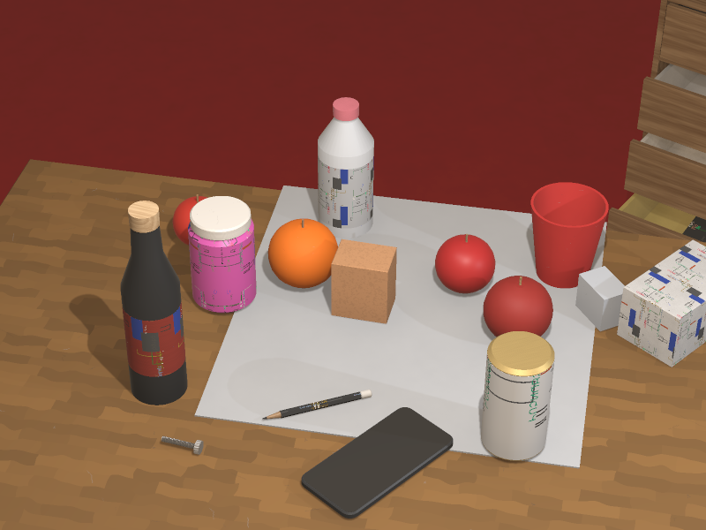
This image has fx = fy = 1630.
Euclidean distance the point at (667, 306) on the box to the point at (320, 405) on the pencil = 0.38 m
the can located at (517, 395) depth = 1.58 m
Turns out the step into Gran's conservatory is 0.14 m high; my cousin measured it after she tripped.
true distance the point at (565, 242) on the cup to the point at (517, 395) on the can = 0.28 m
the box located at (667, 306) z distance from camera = 1.73 m
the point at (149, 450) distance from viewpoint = 1.65 m
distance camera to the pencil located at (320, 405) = 1.7 m
